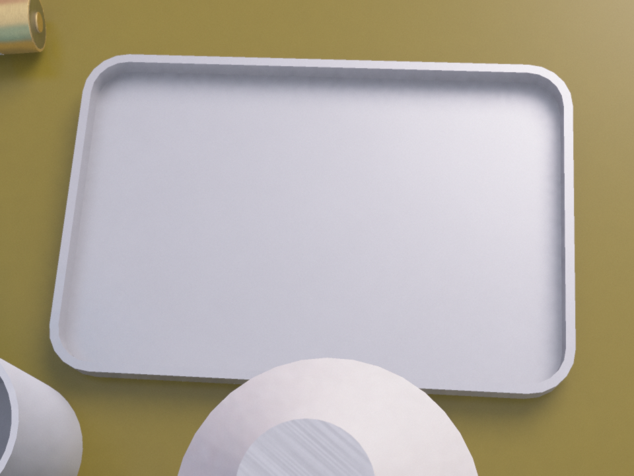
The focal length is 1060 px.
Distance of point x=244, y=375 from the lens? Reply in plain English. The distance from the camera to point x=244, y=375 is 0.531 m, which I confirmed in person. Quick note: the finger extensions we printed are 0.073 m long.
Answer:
The z-distance from the camera to point x=244, y=375 is 0.531 m.
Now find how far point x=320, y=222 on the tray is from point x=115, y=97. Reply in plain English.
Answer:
The 3D distance between point x=320, y=222 on the tray and point x=115, y=97 comes to 0.139 m.
